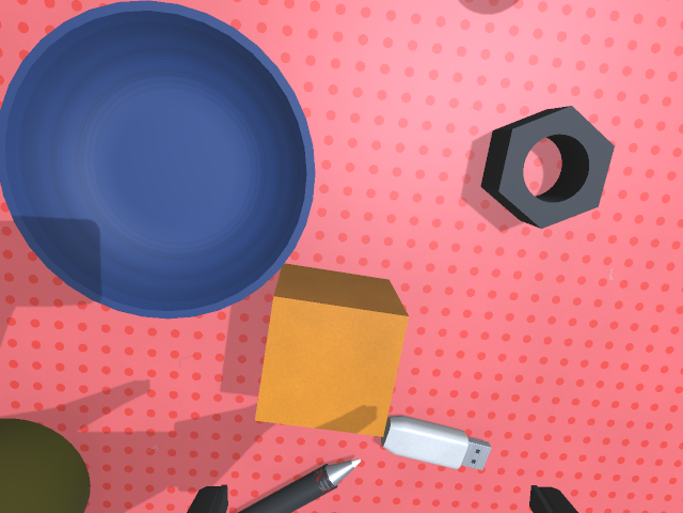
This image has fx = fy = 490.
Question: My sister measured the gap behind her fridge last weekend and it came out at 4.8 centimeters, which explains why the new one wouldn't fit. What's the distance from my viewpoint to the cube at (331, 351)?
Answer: about 16.3 centimeters

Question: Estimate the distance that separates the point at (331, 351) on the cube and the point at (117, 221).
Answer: about 9.8 centimeters

